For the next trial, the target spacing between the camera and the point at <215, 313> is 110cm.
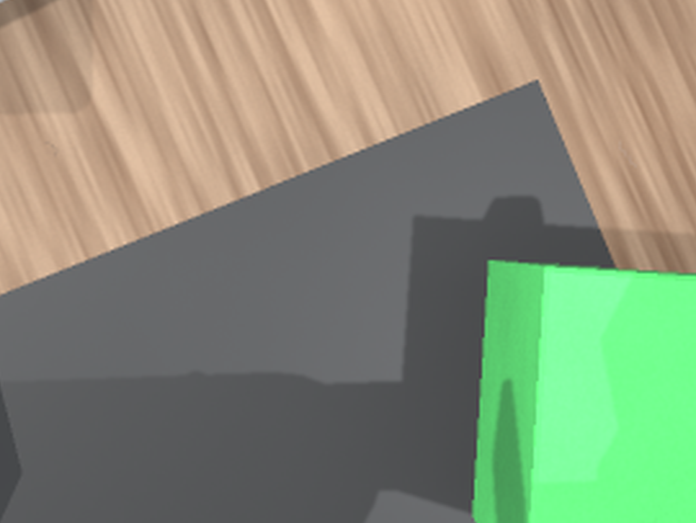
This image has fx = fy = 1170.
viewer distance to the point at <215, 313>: 25.1cm
